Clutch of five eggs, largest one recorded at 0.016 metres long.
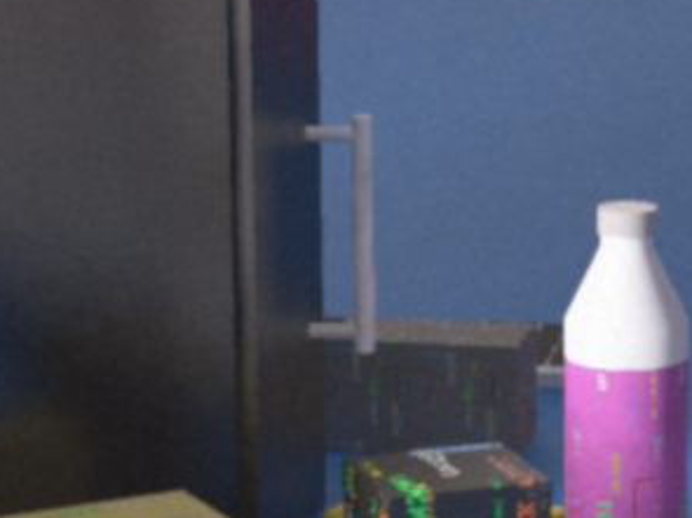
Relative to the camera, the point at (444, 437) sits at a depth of 1.75 metres.
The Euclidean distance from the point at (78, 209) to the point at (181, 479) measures 0.15 metres.
